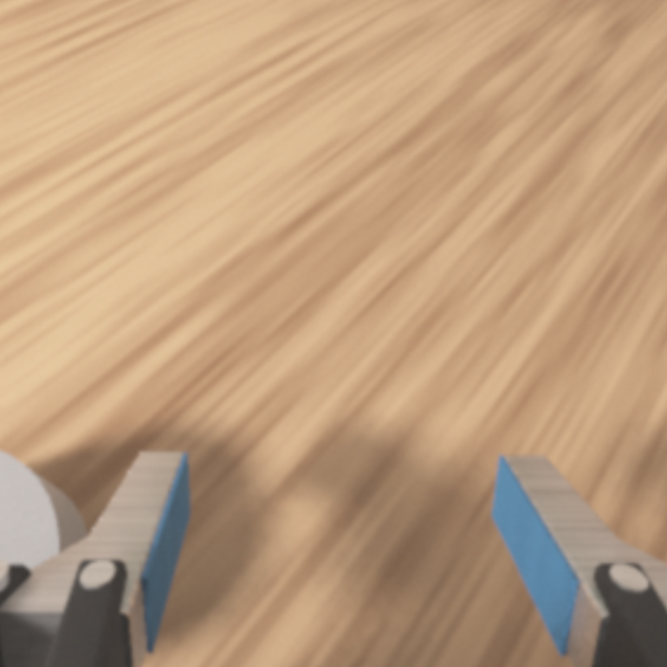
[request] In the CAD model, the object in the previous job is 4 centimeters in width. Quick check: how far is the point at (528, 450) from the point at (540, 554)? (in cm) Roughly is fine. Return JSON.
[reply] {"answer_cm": 7}
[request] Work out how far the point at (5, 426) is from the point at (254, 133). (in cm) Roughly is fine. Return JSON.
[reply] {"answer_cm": 13}
